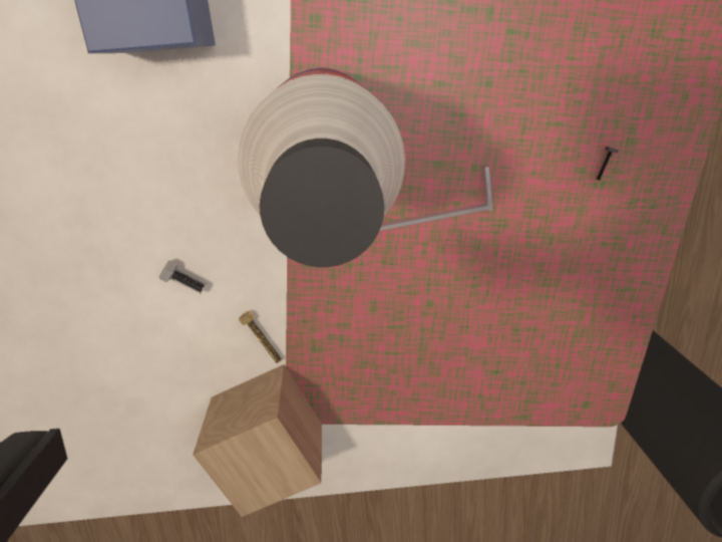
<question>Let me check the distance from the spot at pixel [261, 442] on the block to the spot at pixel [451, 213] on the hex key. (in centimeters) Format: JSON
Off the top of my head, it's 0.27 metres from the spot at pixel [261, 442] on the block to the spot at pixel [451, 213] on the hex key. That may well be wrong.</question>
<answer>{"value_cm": 17.3}</answer>
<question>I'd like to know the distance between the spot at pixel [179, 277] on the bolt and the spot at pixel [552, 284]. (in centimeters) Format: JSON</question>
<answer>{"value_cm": 23.2}</answer>
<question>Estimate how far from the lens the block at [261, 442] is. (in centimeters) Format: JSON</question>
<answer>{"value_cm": 30.3}</answer>
